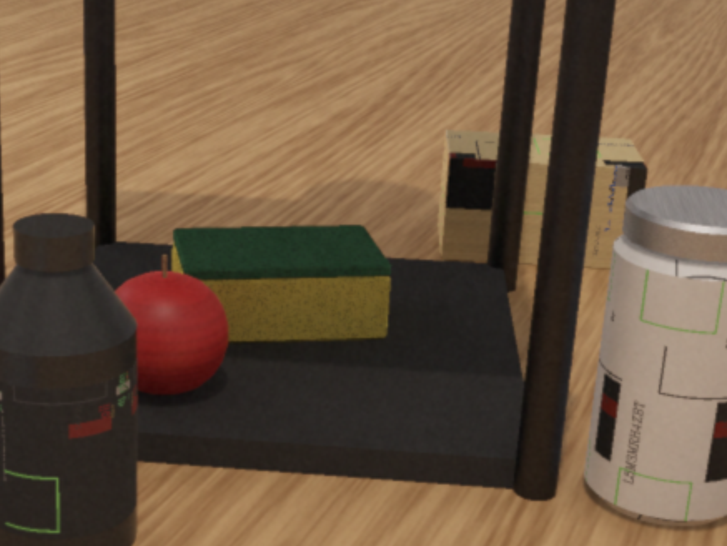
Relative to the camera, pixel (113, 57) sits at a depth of 842 millimetres.
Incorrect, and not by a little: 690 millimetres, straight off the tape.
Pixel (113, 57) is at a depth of 690 millimetres.
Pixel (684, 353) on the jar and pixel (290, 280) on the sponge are 179 millimetres apart.
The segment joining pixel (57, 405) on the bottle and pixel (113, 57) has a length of 294 millimetres.
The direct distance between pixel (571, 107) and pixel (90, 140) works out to 298 millimetres.
